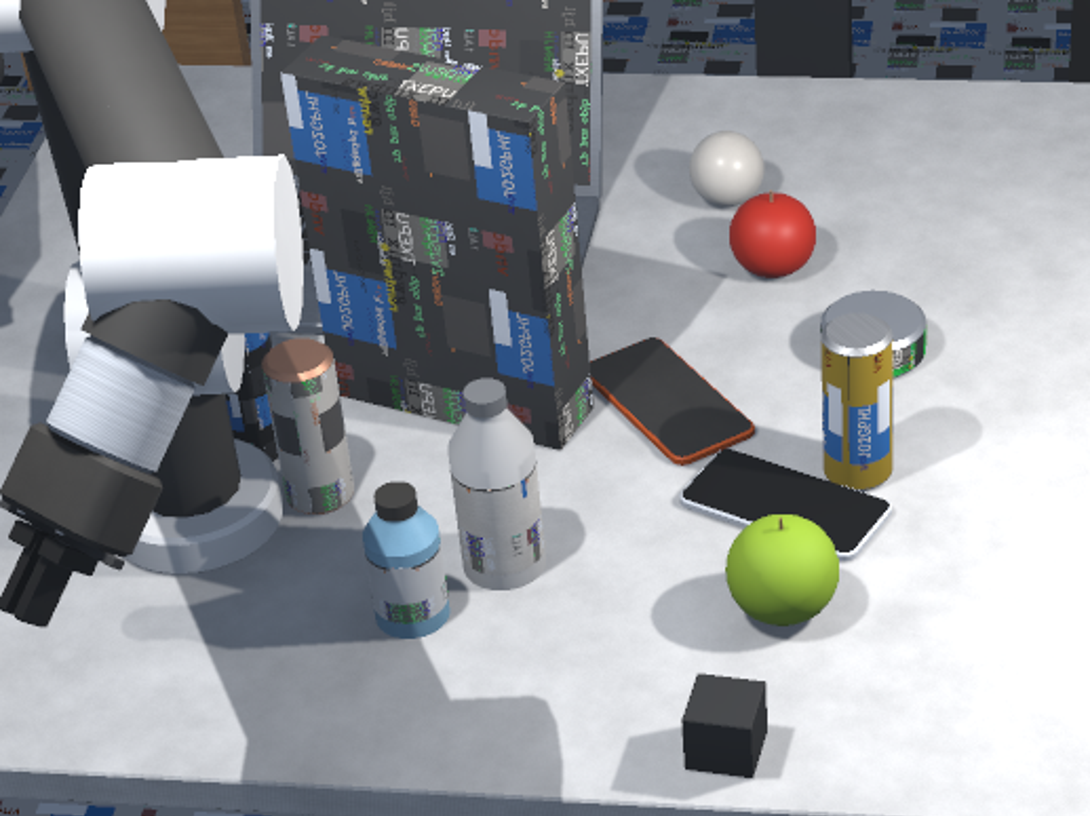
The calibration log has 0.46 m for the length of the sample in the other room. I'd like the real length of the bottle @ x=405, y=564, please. Looks like 0.12 m.
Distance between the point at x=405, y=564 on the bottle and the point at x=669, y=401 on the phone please 0.32 m or so.
